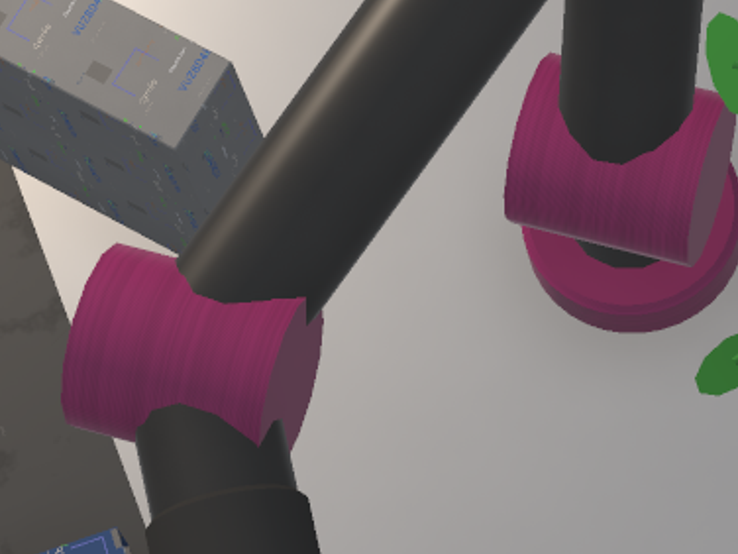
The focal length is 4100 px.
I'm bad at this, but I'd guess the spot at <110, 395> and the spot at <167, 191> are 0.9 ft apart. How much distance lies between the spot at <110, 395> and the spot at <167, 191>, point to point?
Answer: ~0.8 ft
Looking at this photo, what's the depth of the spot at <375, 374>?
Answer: The camera is 6.8 ft from the spot at <375, 374>.
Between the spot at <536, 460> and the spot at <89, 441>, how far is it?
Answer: Straight line: 0.7 ft.
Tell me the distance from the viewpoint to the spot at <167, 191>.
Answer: About 6.5 ft.
